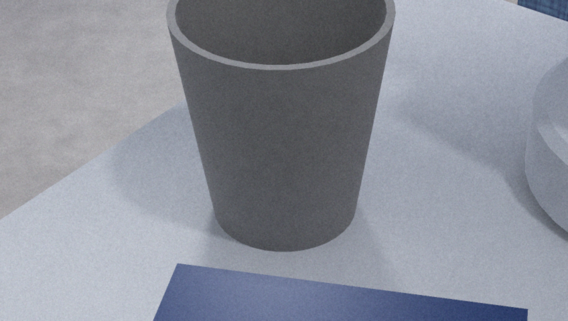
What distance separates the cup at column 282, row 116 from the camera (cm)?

Around 37 centimetres.

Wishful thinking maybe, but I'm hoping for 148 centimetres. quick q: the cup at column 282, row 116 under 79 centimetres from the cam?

Yes.

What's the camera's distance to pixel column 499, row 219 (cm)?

Around 43 centimetres.

